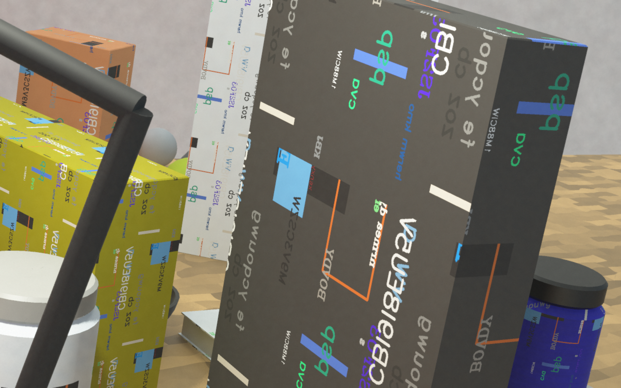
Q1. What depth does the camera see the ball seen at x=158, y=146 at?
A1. ~136.1 cm

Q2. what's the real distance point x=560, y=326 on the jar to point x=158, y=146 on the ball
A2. ~73.5 cm

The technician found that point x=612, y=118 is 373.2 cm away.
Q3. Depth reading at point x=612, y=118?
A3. 373.2 cm

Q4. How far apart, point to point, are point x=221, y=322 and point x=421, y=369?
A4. ~19.8 cm

